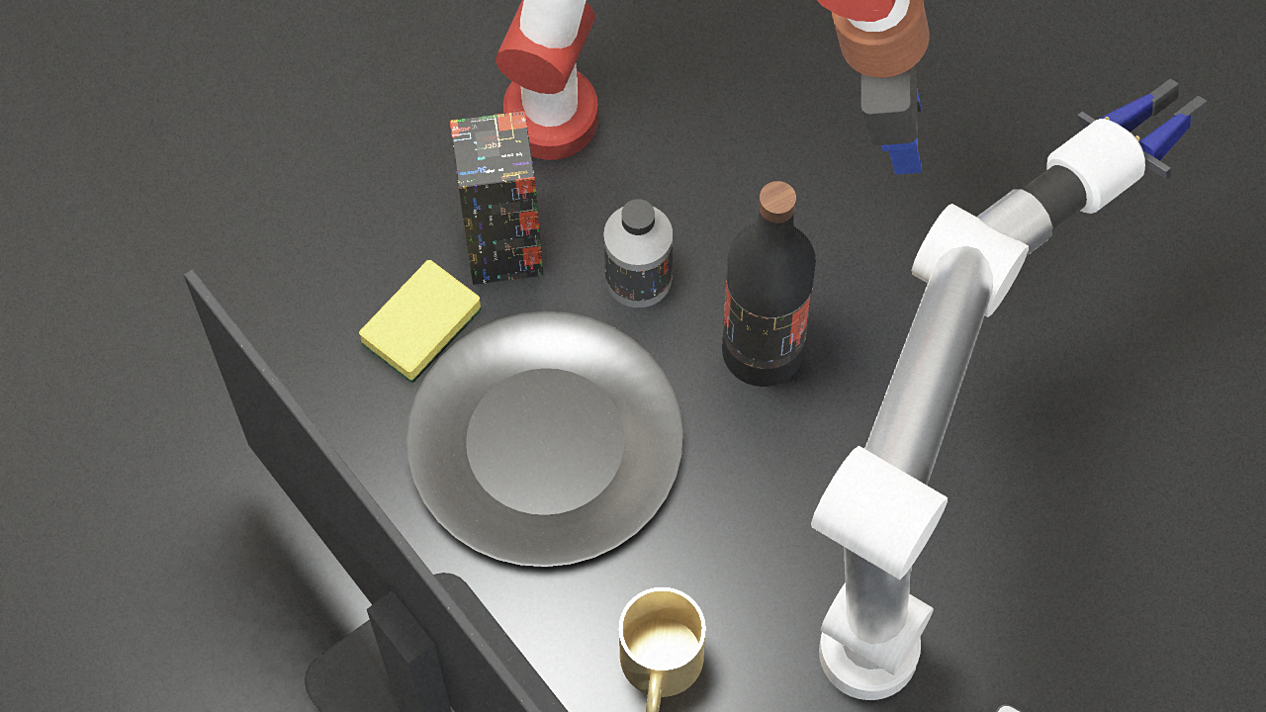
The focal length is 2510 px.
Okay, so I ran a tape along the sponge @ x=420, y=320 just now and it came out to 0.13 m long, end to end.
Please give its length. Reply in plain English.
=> It's 0.13 m long.
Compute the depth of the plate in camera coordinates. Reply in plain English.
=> 2.9 m from the camera.
